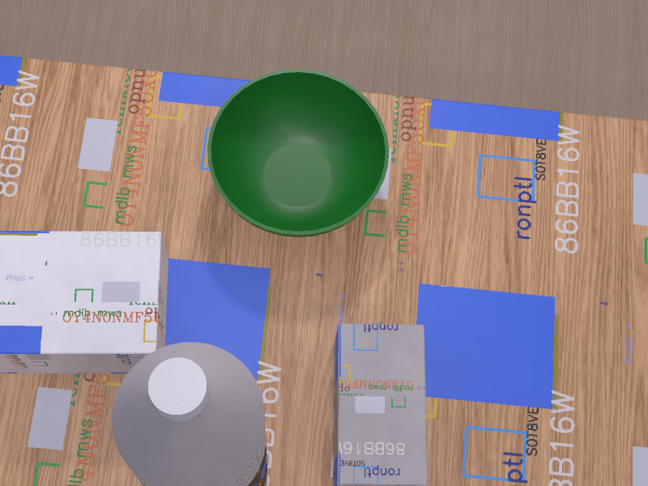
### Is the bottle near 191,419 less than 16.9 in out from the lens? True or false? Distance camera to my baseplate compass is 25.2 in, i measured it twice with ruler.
false

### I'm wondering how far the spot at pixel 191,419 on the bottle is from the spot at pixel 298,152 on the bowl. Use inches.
16.1

